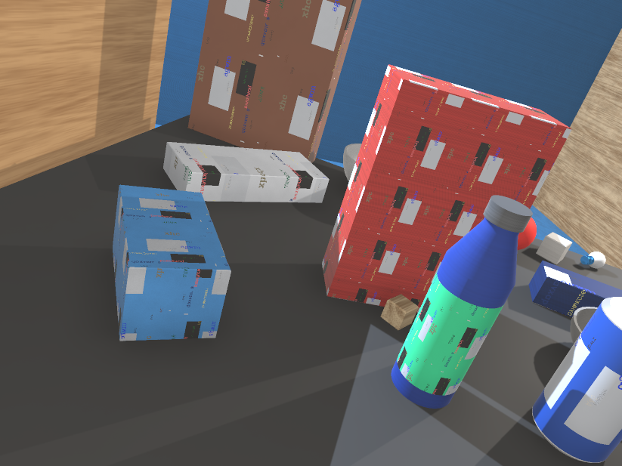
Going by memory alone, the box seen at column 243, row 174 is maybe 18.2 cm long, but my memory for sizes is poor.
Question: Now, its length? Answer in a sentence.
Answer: My estimate is 20.6 cm.

